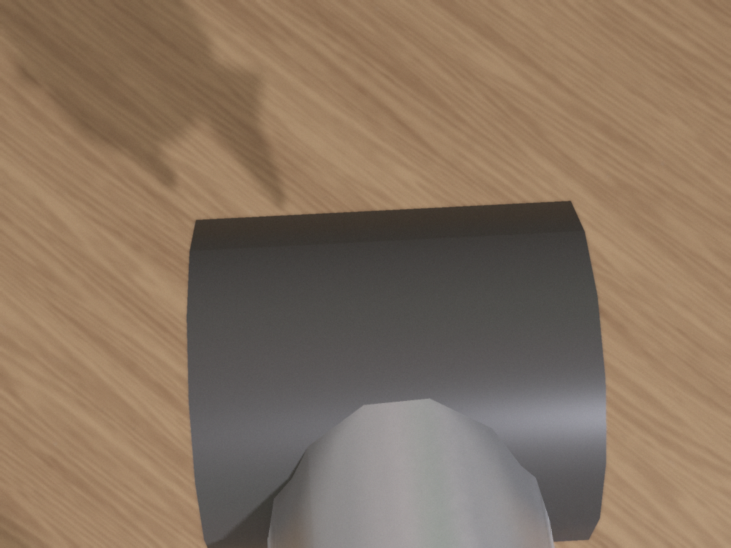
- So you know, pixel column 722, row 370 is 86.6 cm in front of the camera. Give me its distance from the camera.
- 86.6 cm
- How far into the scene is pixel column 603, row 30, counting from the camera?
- 92.2 cm
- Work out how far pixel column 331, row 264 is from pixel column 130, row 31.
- 69.1 cm
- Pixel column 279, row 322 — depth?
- 26 cm
